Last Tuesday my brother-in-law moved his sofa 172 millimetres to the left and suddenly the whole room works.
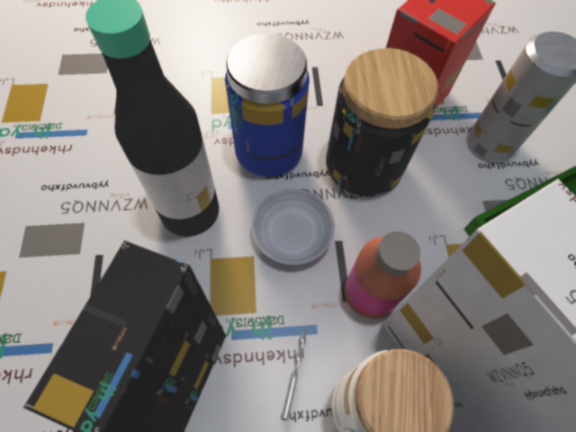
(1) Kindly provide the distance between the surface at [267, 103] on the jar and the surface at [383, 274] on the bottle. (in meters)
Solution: They're about 0.166 meters apart.
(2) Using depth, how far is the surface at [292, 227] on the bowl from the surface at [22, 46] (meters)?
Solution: Estimated: 0.412 meters.
